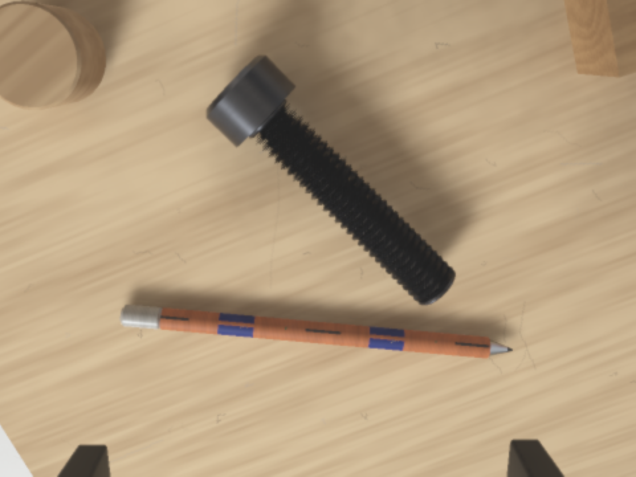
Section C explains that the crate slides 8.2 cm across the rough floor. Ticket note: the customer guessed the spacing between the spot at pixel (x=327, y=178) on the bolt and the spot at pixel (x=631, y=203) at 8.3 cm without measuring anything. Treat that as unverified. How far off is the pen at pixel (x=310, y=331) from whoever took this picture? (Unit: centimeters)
Depth: 20.7 cm.
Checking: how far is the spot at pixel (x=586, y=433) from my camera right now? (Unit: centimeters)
The spot at pixel (x=586, y=433) sits about 22.8 cm away.
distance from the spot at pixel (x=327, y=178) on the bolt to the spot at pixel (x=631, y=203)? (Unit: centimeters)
I get 10.2 cm.
